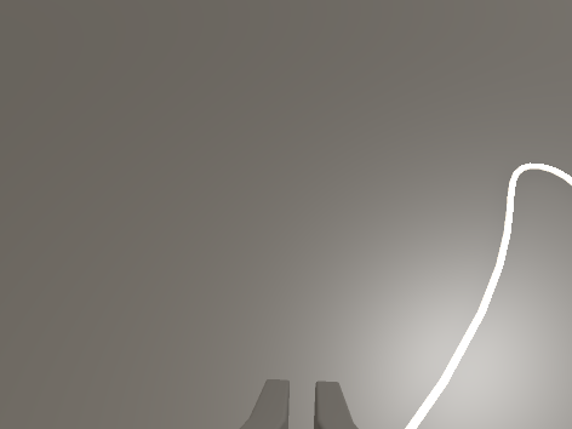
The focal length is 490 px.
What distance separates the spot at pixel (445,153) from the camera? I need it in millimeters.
Approximately 289 mm.
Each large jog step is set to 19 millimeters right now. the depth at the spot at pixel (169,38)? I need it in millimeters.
Depth: 336 mm.
